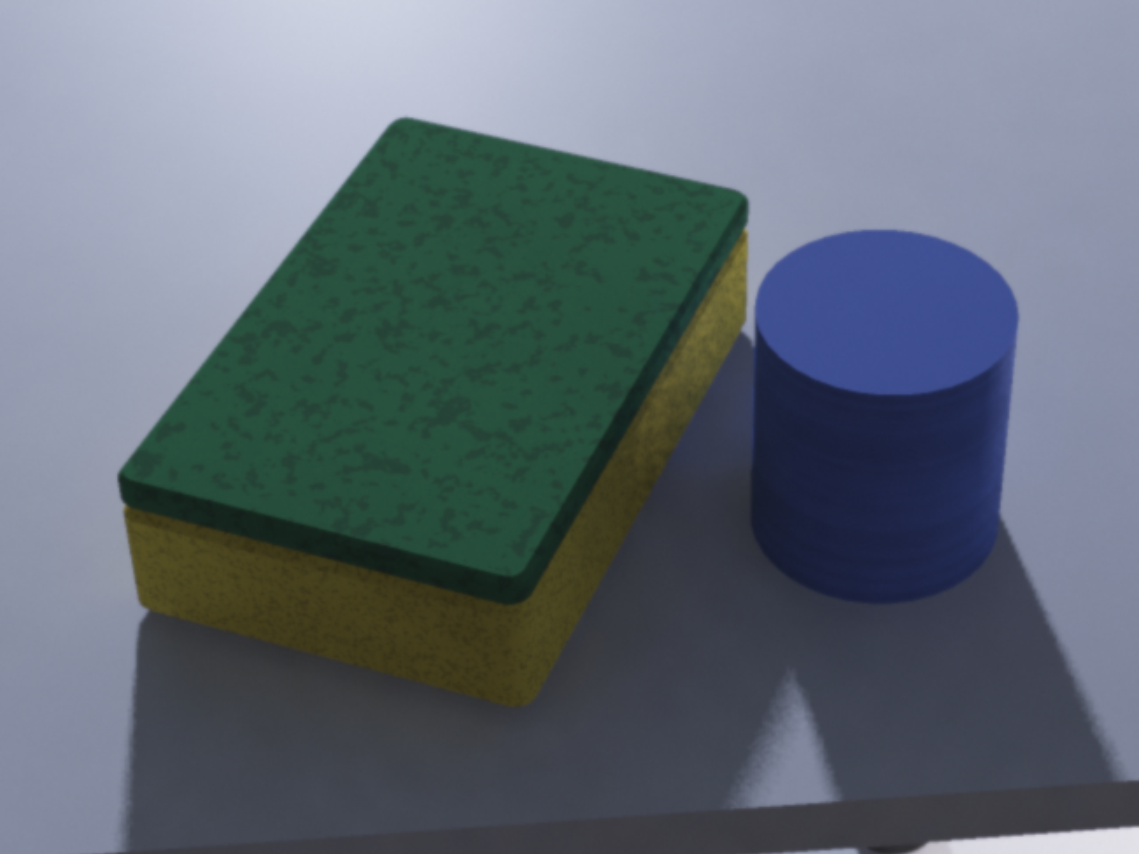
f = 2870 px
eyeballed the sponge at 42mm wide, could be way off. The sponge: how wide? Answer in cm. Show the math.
Distance from the camera ≈ 46.9 cm
Edges: (255, 295), (639, 510)
Span in the image = √((639 - 255)² + (510 - 295)²) = 440 px
Physical span = distance from the camera × span in the image / focal length = 46.9 × 440 / 2870 = 7.2 cm
